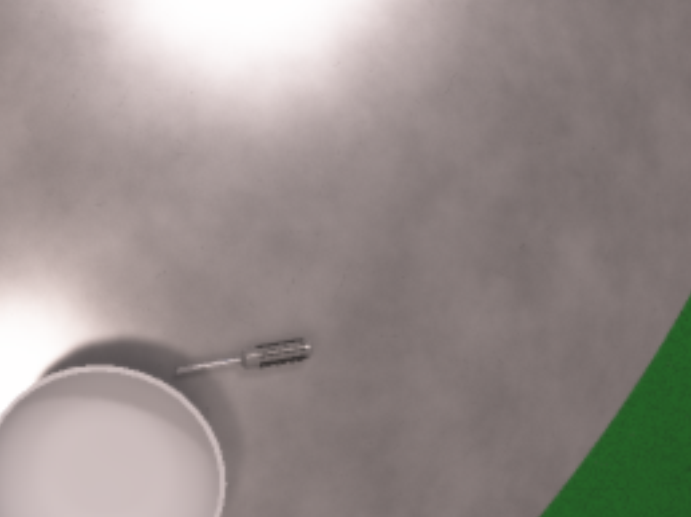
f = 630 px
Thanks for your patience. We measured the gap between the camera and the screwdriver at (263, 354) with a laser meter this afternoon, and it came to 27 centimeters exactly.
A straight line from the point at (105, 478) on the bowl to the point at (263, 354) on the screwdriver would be 9.1 centimeters long.
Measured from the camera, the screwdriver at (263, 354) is 27 centimeters away.
